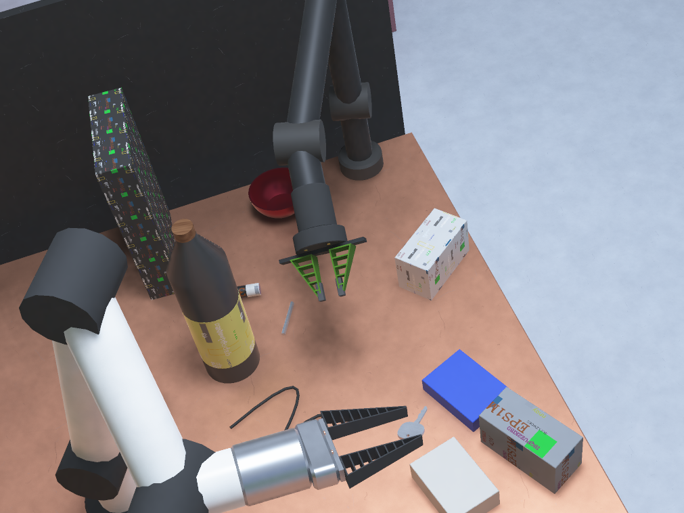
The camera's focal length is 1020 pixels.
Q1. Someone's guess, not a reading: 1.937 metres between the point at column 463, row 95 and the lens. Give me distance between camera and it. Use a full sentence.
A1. The camera is separated from the point at column 463, row 95 by 2.957 metres.

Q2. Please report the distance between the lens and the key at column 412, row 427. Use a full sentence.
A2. The z-distance from the camera to the key at column 412, row 427 is 1.147 metres.

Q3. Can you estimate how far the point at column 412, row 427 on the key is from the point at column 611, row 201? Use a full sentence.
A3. Going straight from the point at column 412, row 427 on the key to the point at column 611, row 201 covers 1.61 metres.

